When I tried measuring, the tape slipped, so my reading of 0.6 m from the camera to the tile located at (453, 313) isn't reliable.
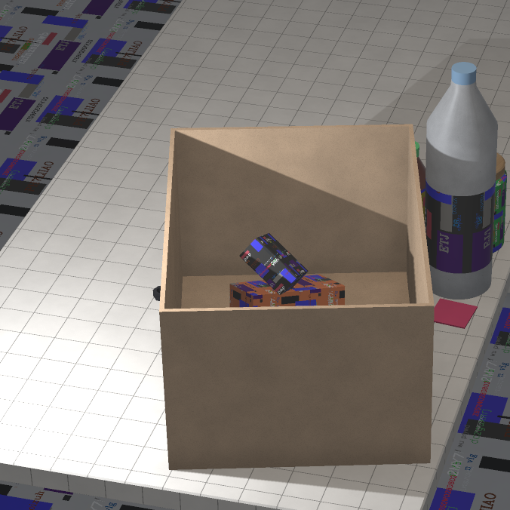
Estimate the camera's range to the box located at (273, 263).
2.58 m.
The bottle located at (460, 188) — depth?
2.72 m.
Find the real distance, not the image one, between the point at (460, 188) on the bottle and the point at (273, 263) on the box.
0.28 m.
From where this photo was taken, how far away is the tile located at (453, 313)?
2.79 m.
